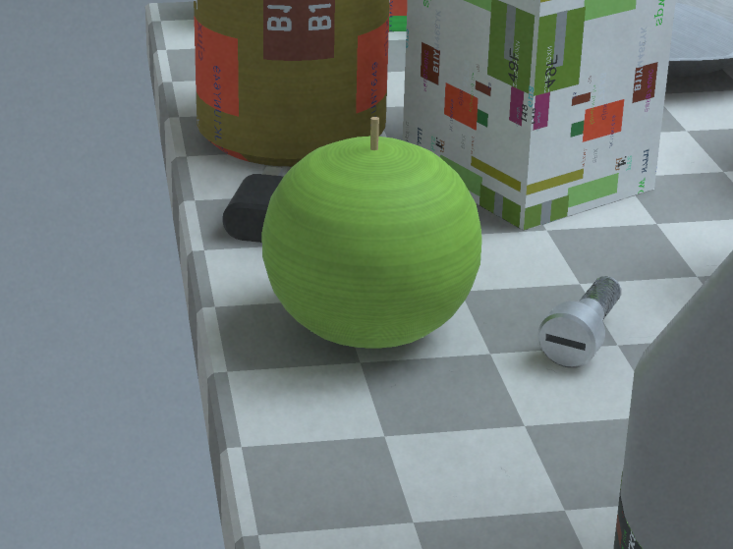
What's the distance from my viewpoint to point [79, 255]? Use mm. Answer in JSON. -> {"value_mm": 2110}
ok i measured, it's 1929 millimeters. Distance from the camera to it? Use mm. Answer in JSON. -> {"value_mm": 1929}
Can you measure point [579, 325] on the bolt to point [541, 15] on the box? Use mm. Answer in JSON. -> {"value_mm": 108}
